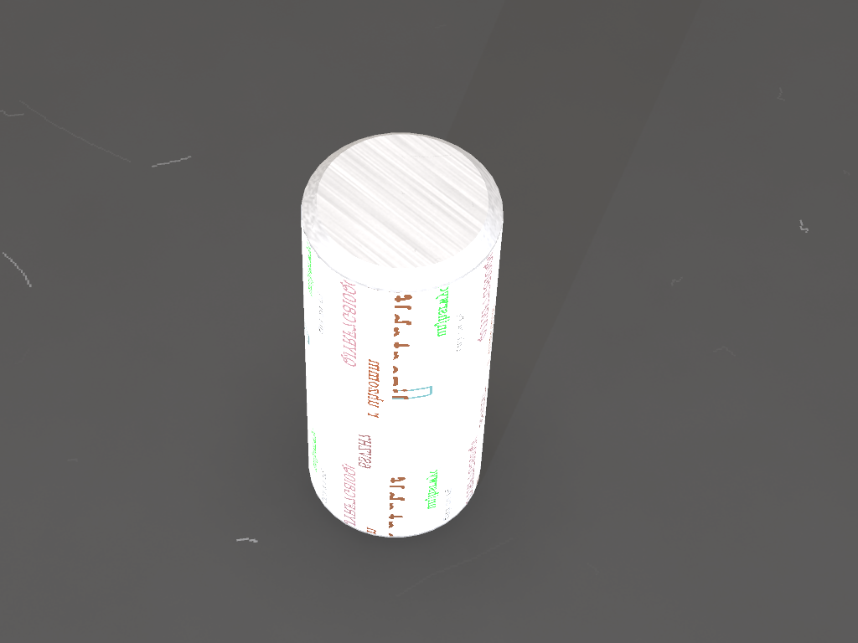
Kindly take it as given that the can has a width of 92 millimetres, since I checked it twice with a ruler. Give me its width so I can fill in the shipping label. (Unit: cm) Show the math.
Actual size = 9.2 cm (given)
There's nothing to calculate: the width is 9.2 cm.
